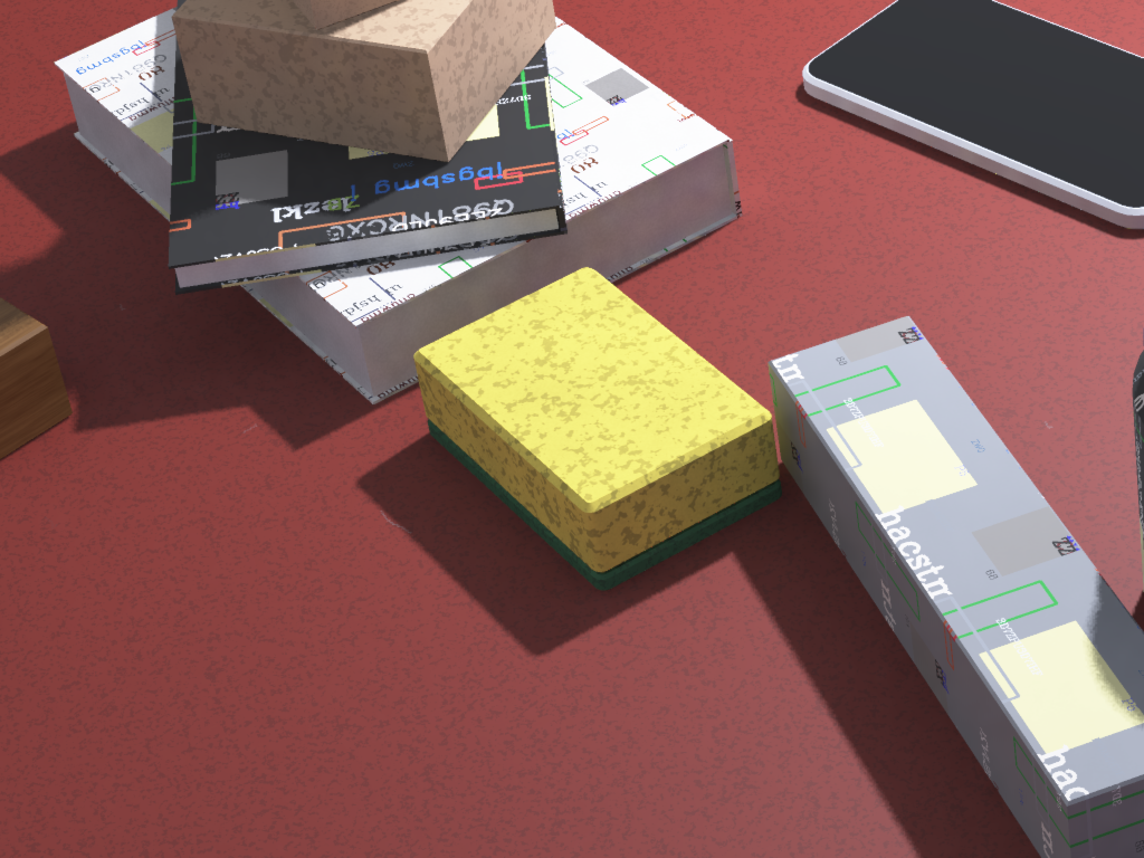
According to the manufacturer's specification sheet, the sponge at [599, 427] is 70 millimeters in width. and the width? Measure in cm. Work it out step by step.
Actual span = 7.0 cm (from the question)
Answer: 7.0 cm
